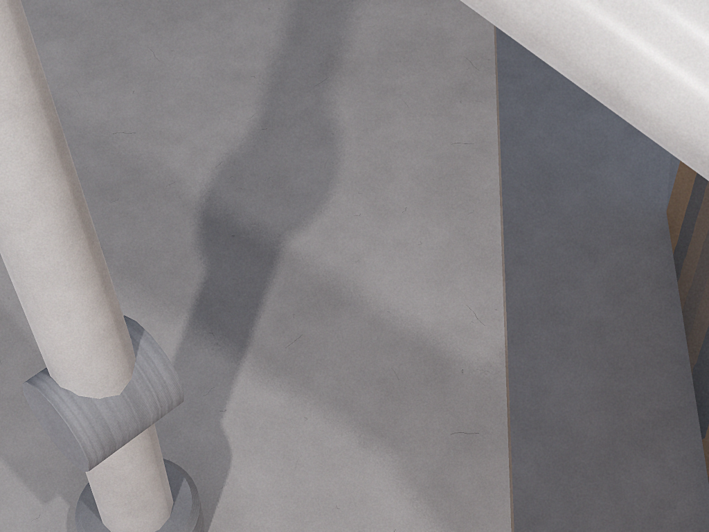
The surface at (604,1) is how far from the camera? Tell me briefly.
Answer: Close to 27.7 cm.
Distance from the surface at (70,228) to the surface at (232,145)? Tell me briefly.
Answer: That's roughly 43 cm.
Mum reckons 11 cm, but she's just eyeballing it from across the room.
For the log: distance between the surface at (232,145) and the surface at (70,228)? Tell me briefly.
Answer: About 43 cm, straight-line.
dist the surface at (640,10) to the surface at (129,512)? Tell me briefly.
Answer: It comes to 46.3 cm.
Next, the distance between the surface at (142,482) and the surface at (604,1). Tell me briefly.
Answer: Around 43.5 cm, point to point.
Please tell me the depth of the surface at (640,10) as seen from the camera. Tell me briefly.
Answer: 27.6 cm from the camera.
